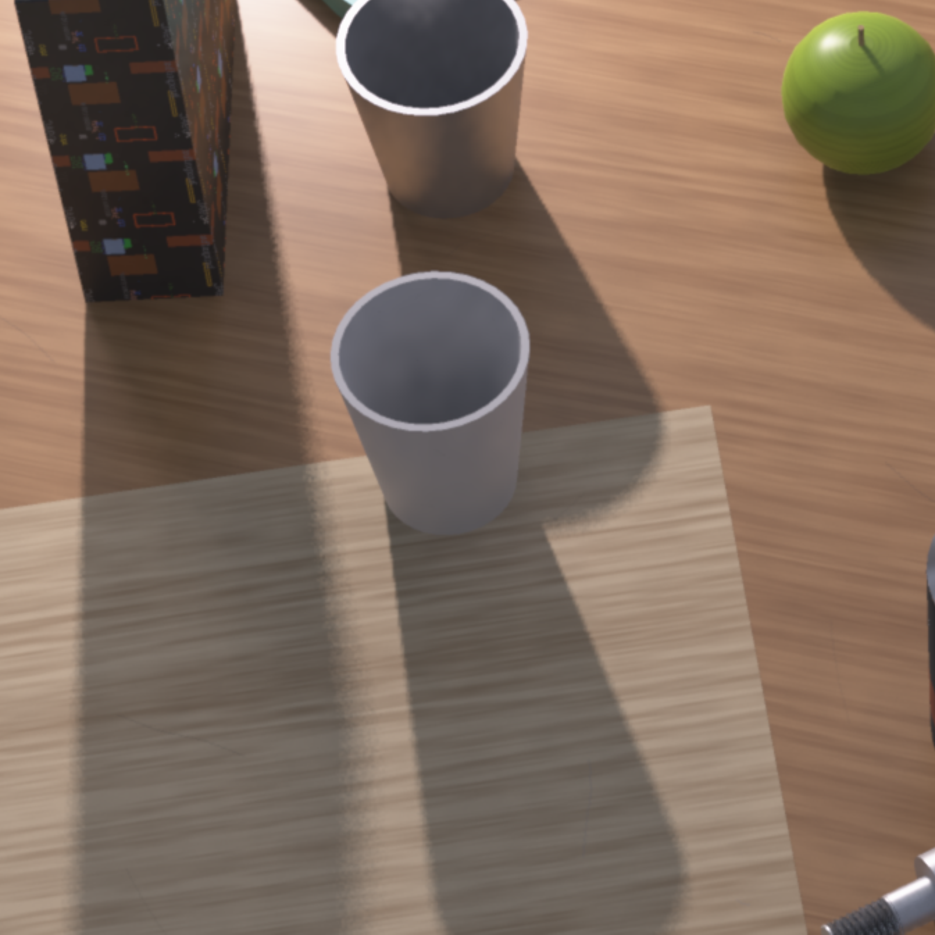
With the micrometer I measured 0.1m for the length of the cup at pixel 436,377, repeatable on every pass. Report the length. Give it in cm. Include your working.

Actual span ≈ 10.0 cm (your figure)
There's nothing to calculate: the length is 10.0 cm.
